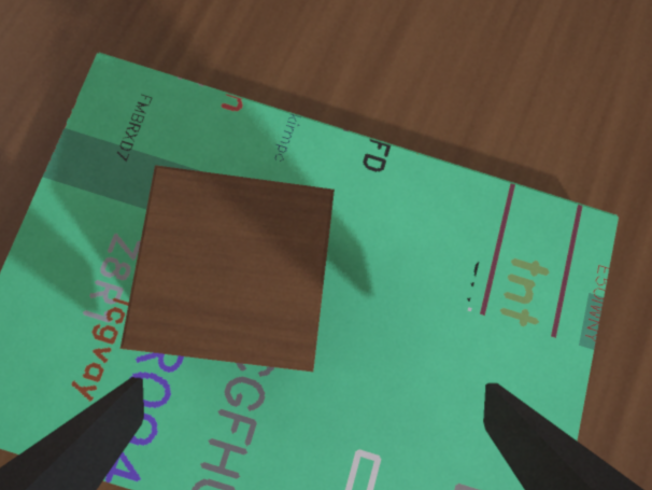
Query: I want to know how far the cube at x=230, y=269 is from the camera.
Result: 4.3 inches
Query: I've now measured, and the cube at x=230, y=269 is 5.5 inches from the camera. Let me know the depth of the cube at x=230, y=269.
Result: 5.5 inches
